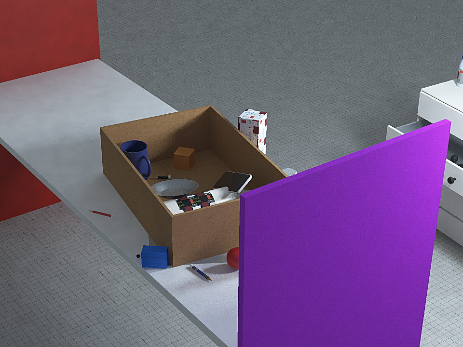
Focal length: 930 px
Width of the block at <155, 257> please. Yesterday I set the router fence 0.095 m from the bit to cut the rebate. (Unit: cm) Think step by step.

Distance ≈ 260.5 cm
Endpoints: (141, 256), (168, 257)
Apparent size = √((168 − 141)² + (257 − 256)²) = 27 px
Real size = distance × apparent size ÷ focal length = 260.5 × 27 ÷ 930 = 7.6 cm
